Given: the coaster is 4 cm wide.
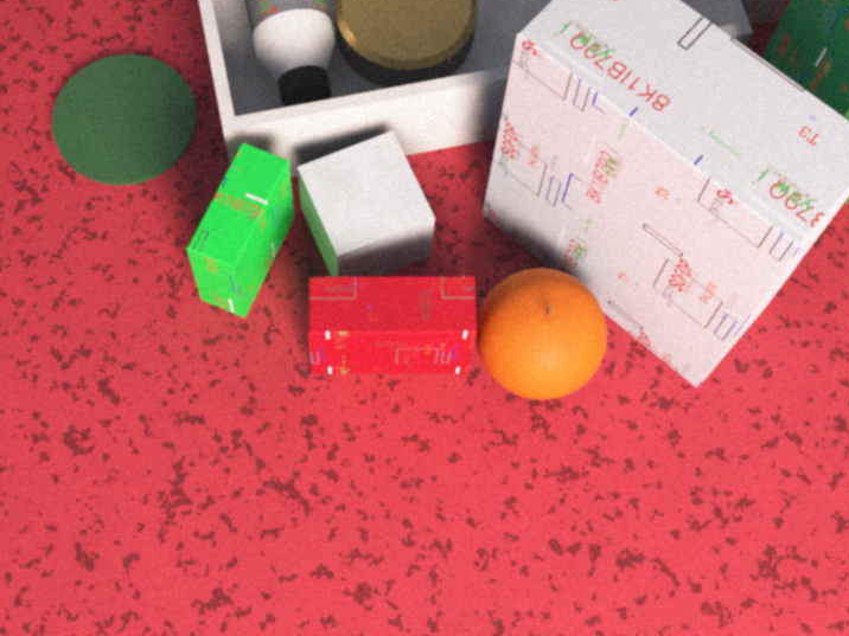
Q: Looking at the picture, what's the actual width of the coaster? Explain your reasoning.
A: Physical span = 4.0 cm, as given
So the width is 4.0 cm.
